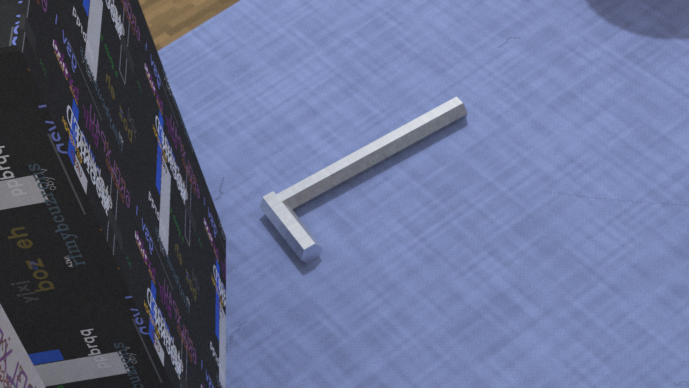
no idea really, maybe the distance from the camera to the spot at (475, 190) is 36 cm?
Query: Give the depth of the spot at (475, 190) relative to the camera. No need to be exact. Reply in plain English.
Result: That's 46 cm.
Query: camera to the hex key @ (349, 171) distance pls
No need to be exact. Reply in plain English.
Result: I'd say 47 cm.
